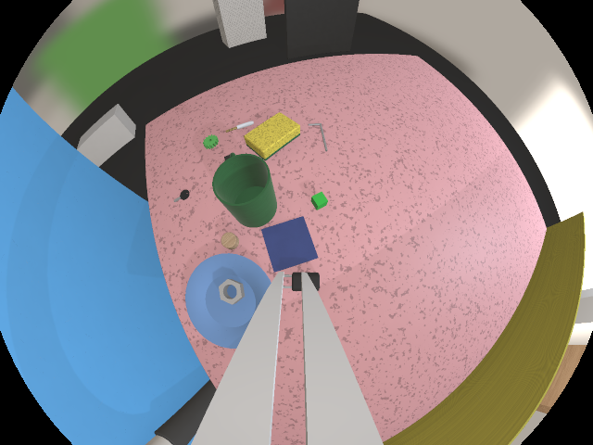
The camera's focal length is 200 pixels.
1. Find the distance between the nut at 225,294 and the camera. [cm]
around 30.6 cm
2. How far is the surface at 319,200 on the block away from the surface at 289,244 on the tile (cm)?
around 9.4 cm
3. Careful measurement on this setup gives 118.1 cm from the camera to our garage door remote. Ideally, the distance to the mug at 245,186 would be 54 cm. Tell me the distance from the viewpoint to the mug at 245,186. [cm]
around 36.8 cm
